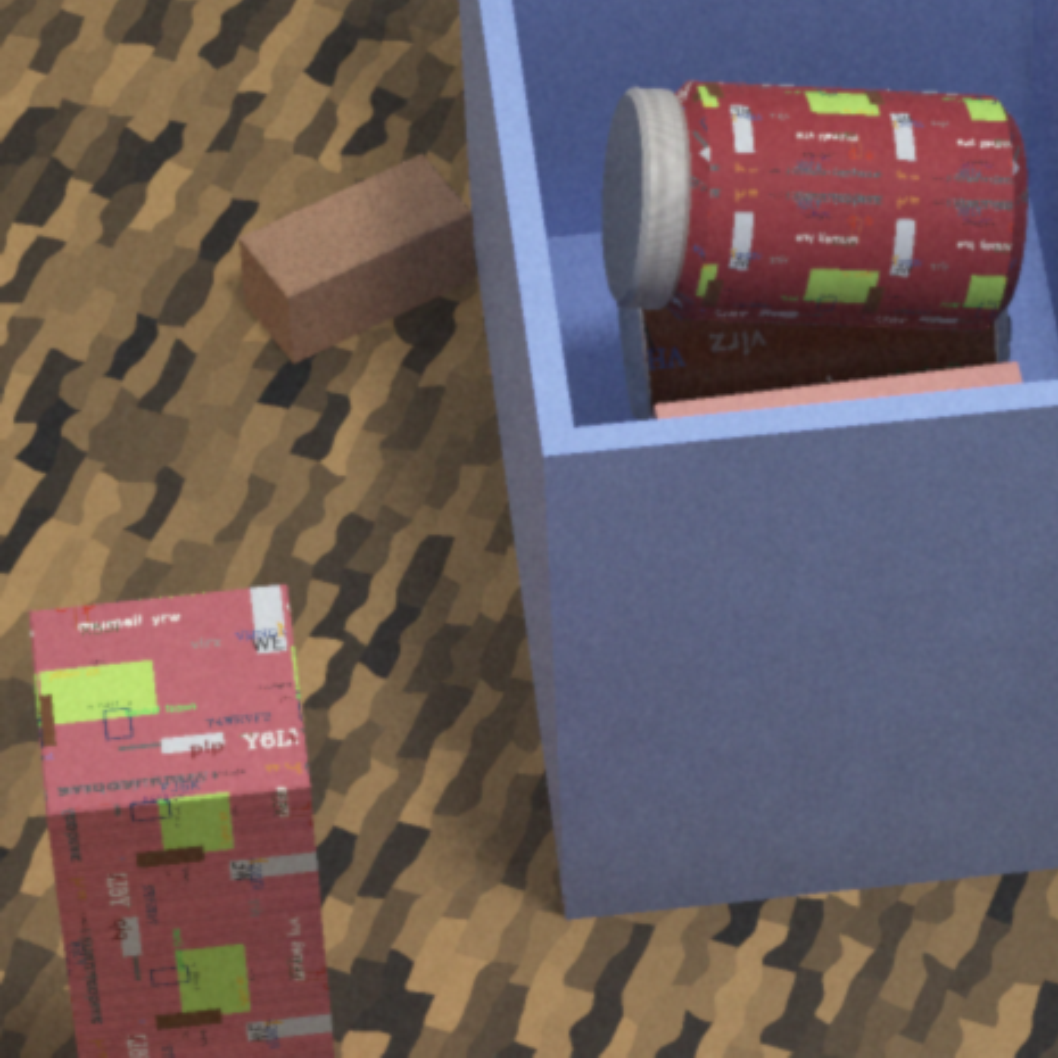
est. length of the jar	0.13 m
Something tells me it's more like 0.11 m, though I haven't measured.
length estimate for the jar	0.13 m
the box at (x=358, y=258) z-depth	2.43 m
